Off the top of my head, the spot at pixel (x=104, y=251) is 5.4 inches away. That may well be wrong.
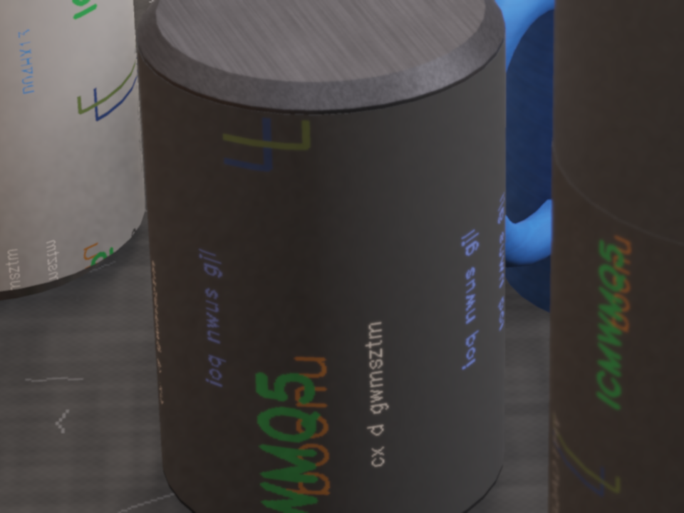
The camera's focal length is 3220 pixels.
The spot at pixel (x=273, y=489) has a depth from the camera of 25.9 inches.
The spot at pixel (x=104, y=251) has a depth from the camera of 30.2 inches.
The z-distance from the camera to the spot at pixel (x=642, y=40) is 18.3 inches.
